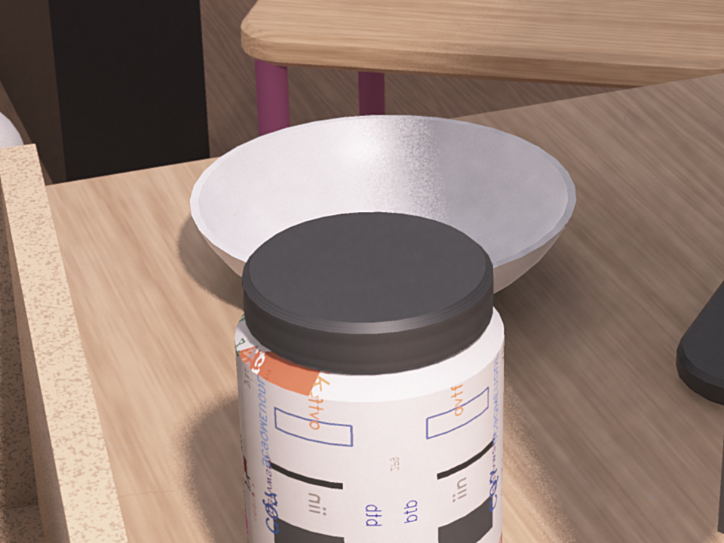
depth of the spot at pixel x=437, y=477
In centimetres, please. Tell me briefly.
I'd estimate 53.6cm.
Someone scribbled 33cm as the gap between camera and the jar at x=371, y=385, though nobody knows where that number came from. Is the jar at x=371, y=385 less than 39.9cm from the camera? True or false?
False.
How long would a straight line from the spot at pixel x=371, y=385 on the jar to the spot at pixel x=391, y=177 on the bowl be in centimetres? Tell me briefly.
About 31cm.
